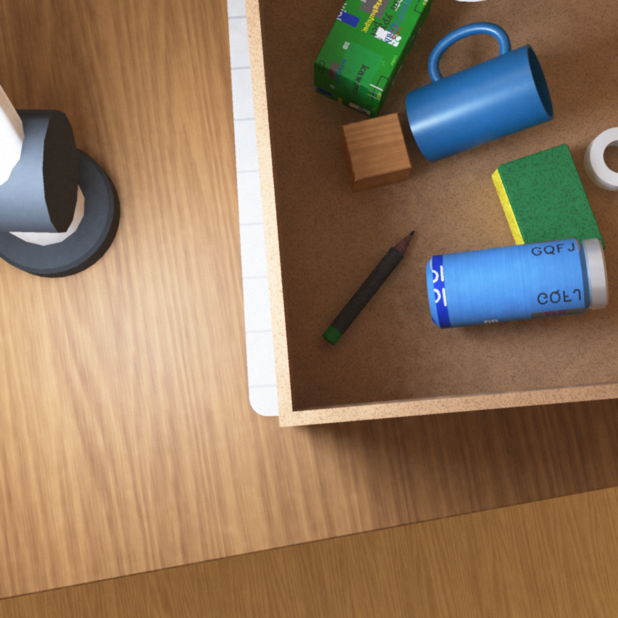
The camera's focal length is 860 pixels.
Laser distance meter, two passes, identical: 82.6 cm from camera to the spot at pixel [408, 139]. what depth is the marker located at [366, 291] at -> About 79.6 cm.
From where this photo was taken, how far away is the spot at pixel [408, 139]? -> 82.6 cm.
